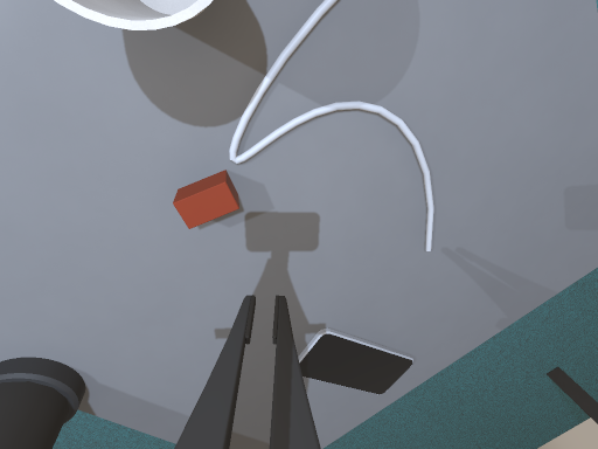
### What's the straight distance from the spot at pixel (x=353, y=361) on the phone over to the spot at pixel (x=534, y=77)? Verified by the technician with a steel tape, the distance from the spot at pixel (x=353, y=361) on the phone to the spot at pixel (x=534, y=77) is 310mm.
In the real scene, the spot at pixel (x=353, y=361) on the phone and the spot at pixel (x=534, y=77) are separated by 310mm, point to point.

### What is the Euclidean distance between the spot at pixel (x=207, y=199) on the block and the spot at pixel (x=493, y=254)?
Going straight from the spot at pixel (x=207, y=199) on the block to the spot at pixel (x=493, y=254) covers 291mm.

